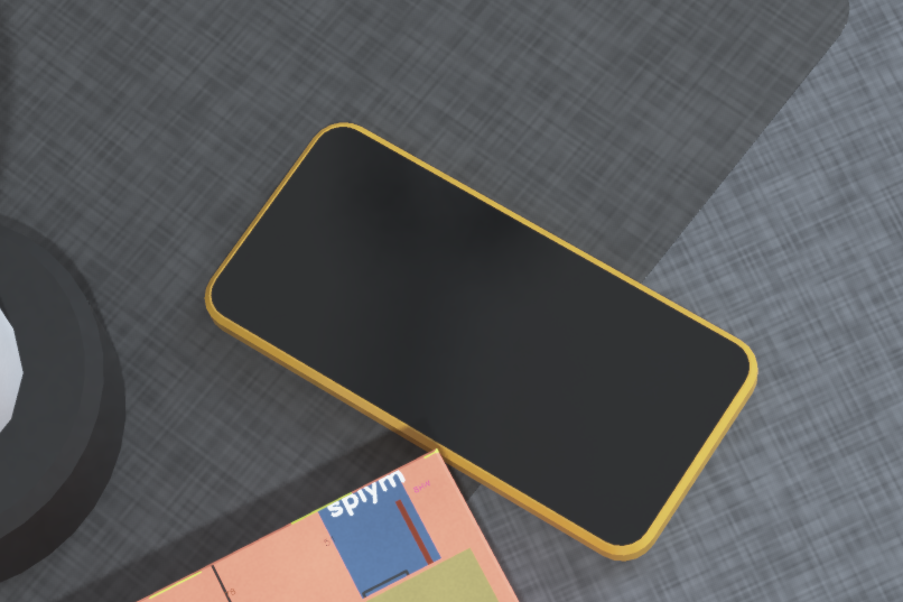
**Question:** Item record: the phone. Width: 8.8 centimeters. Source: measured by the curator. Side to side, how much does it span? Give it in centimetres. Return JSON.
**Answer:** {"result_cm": 8.8}

